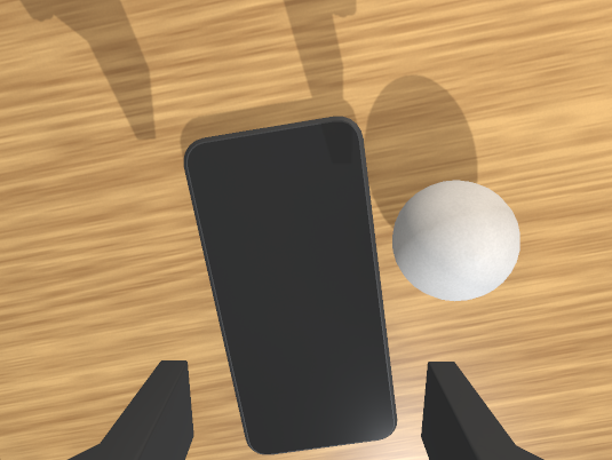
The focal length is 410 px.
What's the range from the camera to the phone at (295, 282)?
~165mm.
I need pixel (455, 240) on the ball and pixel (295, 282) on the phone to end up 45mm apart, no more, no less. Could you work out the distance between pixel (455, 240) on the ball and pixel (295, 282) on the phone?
~65mm.
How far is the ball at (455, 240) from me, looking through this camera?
~128mm.
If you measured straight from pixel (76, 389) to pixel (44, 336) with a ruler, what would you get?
~28mm.
